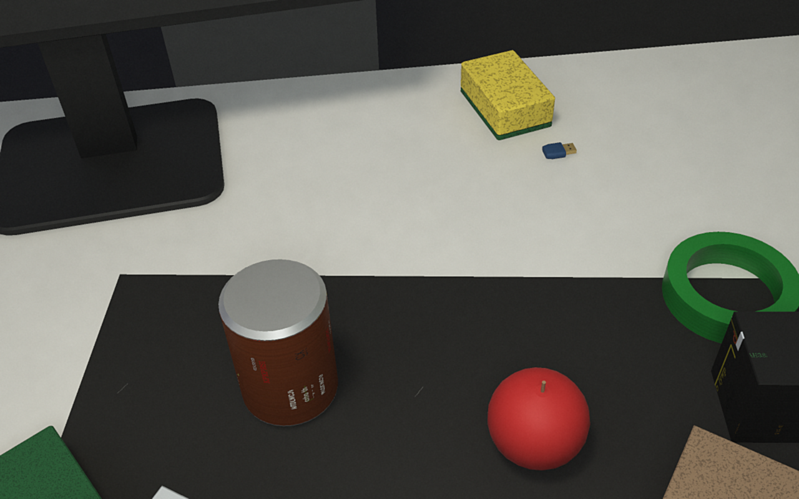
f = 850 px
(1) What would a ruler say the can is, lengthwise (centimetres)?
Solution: approx. 12.6cm
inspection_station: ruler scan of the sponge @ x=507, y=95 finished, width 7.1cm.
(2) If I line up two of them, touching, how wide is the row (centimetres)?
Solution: 14.2cm
